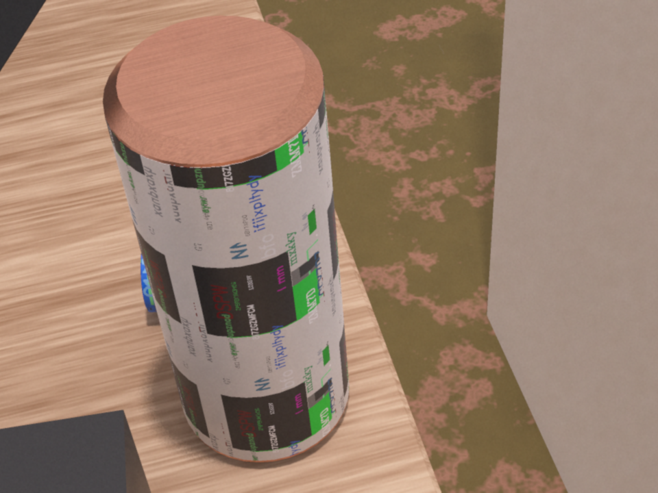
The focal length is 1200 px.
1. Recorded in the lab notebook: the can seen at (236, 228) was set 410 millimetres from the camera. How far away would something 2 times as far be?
820 millimetres
